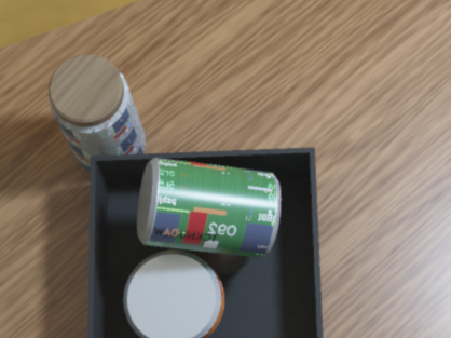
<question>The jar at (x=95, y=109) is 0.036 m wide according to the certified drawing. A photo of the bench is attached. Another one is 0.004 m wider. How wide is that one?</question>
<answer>It works out to 0.04 m.</answer>
